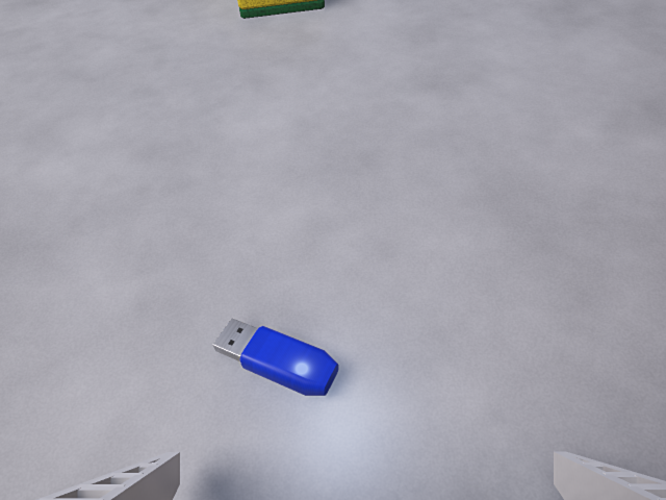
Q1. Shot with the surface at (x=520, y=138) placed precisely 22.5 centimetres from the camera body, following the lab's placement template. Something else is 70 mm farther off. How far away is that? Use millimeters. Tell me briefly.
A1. It works out to 295 mm.

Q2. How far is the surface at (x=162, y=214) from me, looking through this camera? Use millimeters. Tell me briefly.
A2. 207 mm.

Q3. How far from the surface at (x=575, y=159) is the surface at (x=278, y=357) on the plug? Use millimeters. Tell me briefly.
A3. Straight line: 154 mm.

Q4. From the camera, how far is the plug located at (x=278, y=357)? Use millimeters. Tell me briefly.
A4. The depth is 149 mm.

